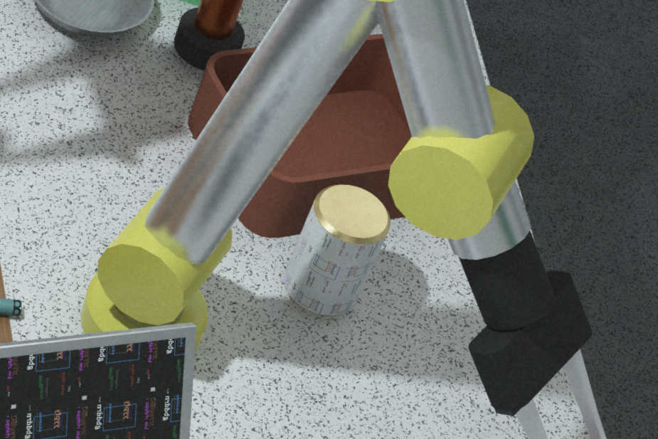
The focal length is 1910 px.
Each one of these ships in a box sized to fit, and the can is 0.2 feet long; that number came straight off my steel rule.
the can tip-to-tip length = 0.2 feet
